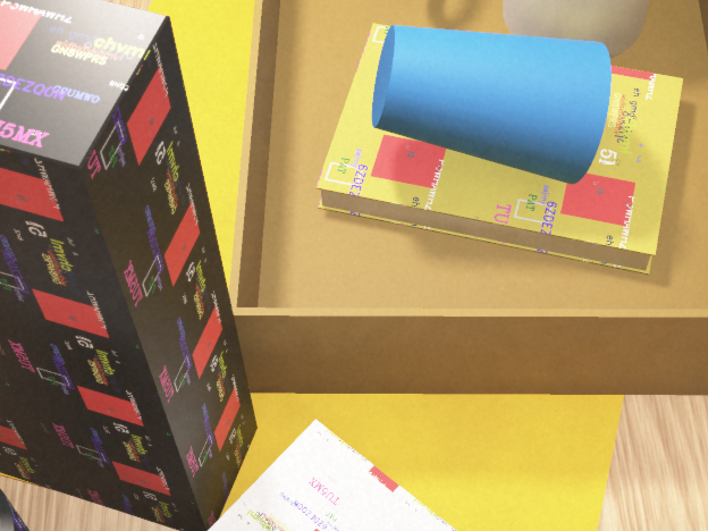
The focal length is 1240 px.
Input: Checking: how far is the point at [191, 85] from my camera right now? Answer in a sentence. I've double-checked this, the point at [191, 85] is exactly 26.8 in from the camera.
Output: Seen from the camera, the point at [191, 85] lies at a depth of 26.8 in.
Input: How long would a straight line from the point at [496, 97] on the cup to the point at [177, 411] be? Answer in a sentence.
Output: The straight-line distance between the point at [496, 97] on the cup and the point at [177, 411] is 8.4 in.
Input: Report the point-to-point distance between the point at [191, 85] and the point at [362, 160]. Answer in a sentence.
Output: The distance from the point at [191, 85] to the point at [362, 160] is 4.7 in.
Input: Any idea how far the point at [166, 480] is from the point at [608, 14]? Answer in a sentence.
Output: The segment joining the point at [166, 480] and the point at [608, 14] has a length of 13.3 in.
